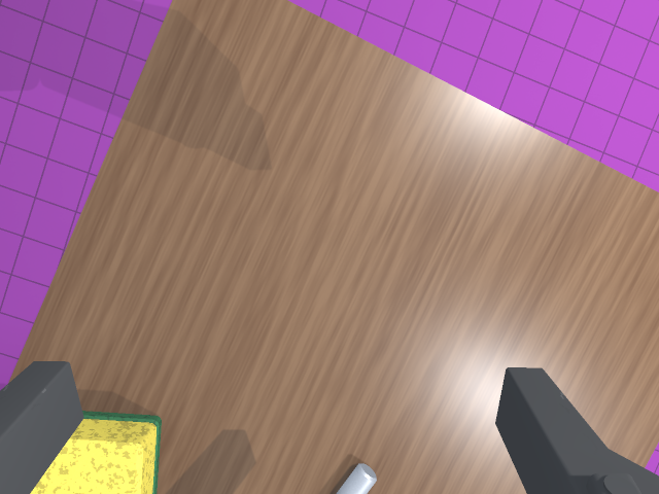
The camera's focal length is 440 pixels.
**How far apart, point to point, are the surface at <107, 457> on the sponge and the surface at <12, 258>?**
Approx. 96 mm

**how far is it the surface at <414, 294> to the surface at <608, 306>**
Approx. 96 mm

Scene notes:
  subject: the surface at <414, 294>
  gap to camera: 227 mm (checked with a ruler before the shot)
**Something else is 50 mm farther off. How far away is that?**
277 mm

